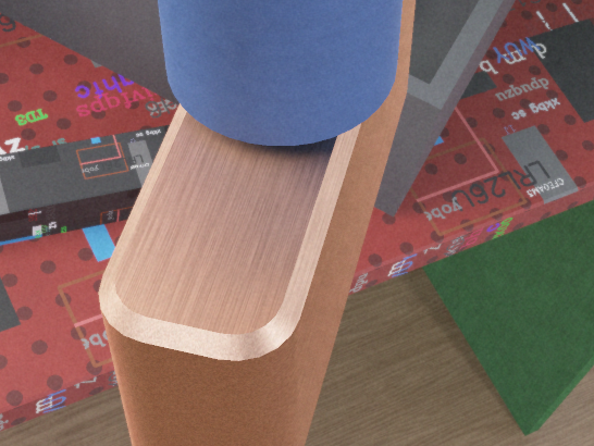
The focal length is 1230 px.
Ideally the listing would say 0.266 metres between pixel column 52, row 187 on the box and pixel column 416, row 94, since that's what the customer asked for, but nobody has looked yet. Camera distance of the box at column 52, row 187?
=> 0.742 metres.
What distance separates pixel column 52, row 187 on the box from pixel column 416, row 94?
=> 0.224 metres.
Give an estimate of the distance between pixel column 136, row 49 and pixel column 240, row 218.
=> 0.603 metres.
